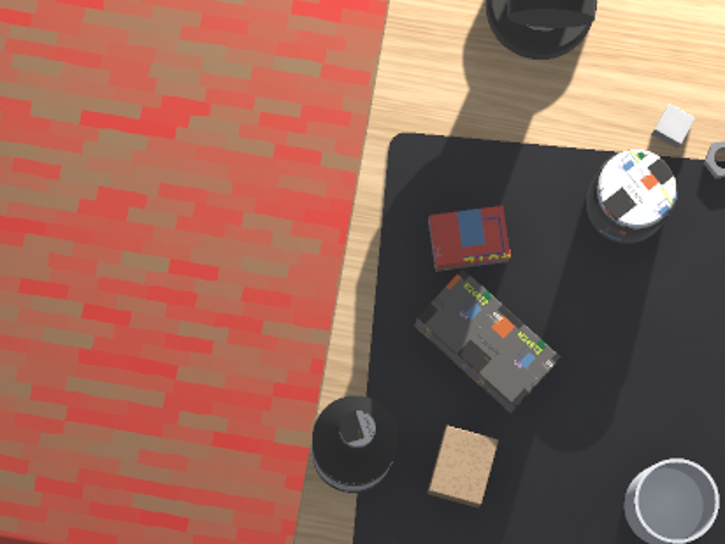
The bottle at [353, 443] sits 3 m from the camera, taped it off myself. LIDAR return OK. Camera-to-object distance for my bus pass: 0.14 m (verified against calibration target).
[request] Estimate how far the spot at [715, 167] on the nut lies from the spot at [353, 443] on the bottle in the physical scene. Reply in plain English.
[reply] From the spot at [353, 443] on the bottle to the spot at [715, 167] on the nut it is 0.65 m.
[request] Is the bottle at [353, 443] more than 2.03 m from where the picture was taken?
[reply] Yes.
